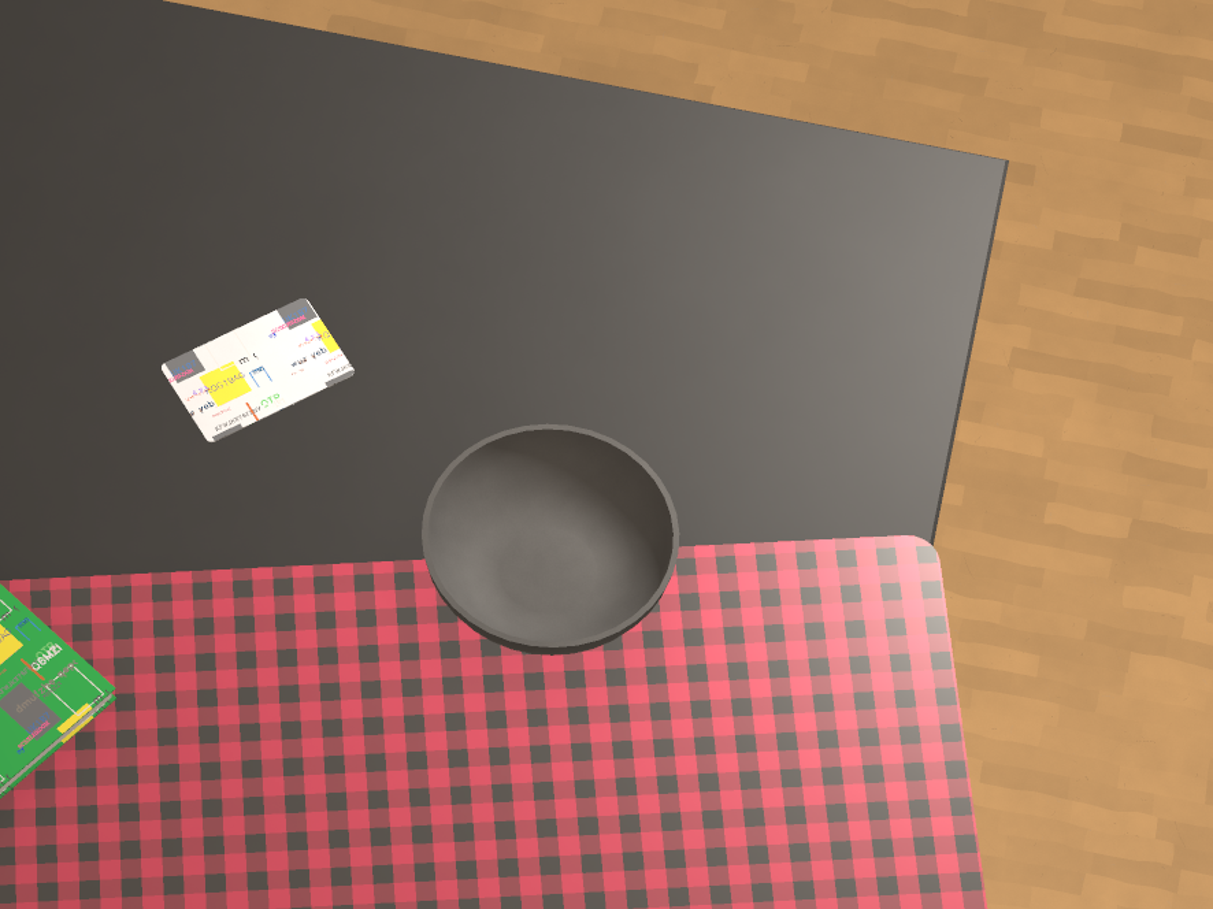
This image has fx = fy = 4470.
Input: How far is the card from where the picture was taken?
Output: About 2.3 m.
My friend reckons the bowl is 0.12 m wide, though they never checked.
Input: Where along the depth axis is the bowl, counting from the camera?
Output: About 2.24 m.
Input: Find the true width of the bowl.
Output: About 0.13 m.
